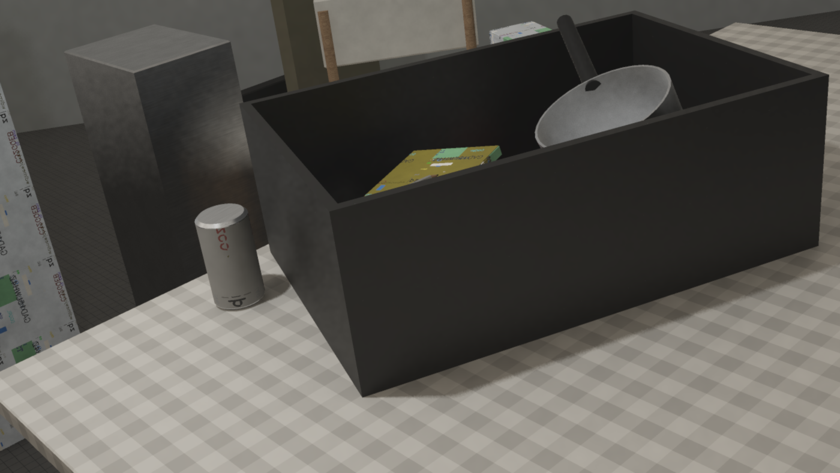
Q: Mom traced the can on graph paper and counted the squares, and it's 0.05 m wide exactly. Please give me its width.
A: 0.05 m
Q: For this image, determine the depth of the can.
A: 0.96 m
